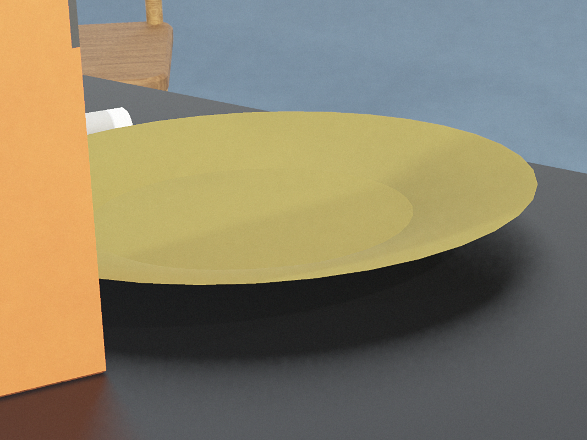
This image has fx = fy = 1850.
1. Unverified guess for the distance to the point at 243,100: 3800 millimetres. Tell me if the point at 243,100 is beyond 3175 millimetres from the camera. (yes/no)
Yes.
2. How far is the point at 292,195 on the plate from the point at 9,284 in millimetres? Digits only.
192
